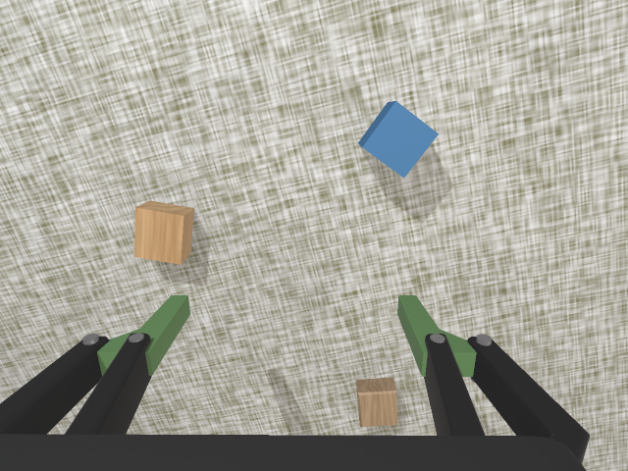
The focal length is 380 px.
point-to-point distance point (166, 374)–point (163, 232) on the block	4 inches
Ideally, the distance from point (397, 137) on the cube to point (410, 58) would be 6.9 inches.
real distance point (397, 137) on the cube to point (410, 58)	1.7 inches
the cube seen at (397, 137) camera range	6.7 inches
